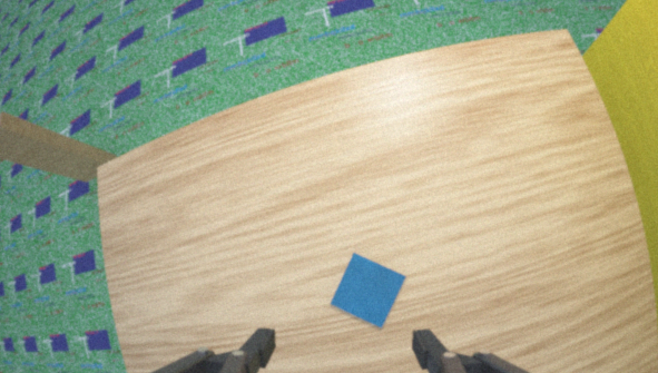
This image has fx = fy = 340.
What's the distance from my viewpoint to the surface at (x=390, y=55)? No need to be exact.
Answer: 122 centimetres
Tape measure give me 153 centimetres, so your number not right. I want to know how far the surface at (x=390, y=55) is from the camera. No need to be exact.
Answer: 153 centimetres
